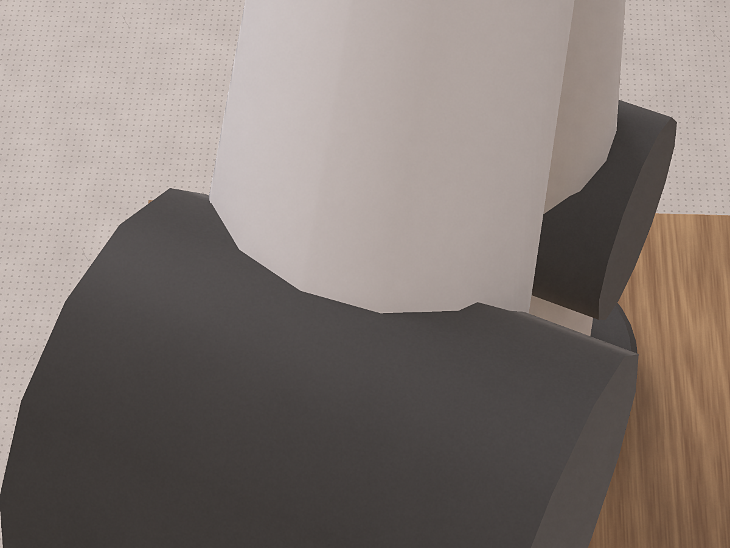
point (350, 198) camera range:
40 centimetres
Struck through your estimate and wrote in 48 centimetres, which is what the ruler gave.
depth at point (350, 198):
48 centimetres
